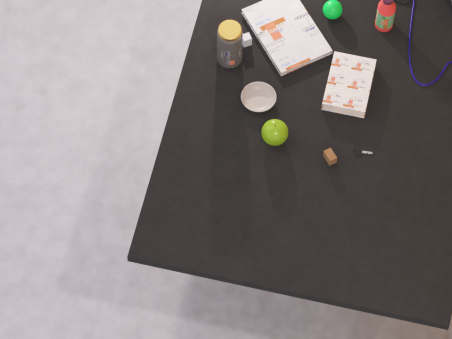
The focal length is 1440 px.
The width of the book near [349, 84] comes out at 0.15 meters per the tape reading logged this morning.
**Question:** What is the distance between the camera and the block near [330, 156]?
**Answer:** Approx. 4.83 meters.

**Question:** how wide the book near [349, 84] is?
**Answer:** 0.15 meters.

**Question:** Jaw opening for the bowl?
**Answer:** Approx. 0.12 meters.

